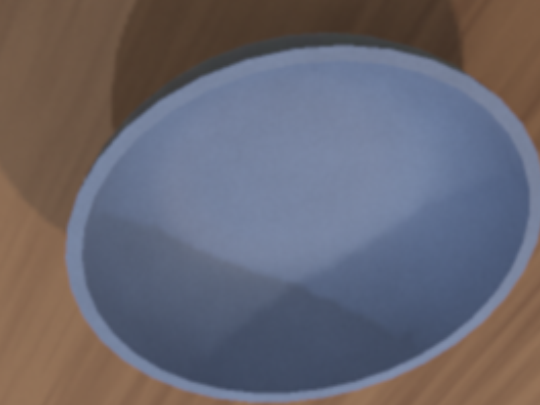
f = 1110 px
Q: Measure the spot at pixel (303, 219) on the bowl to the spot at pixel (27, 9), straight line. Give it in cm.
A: About 7.7cm.
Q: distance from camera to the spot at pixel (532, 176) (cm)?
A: About 21.7cm.
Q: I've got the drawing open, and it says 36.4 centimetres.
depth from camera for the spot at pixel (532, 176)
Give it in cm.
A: 36.4cm.
